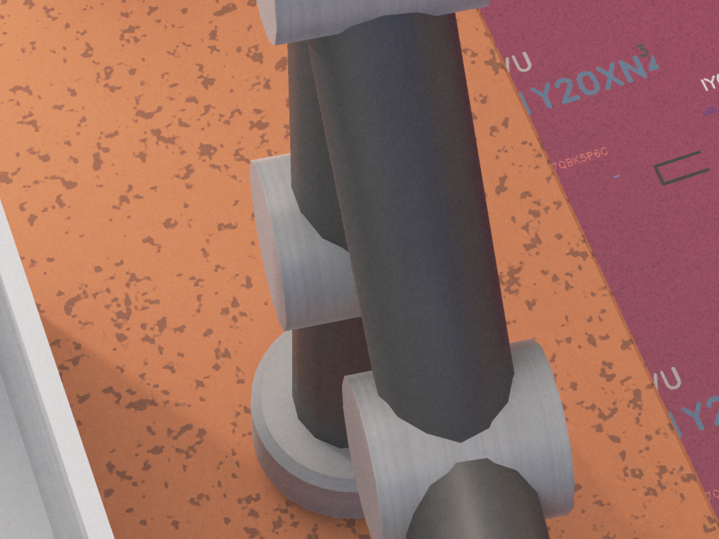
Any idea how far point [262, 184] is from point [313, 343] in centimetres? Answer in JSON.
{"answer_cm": 8.9}
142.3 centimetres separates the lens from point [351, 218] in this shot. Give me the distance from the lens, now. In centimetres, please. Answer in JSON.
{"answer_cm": 142.3}
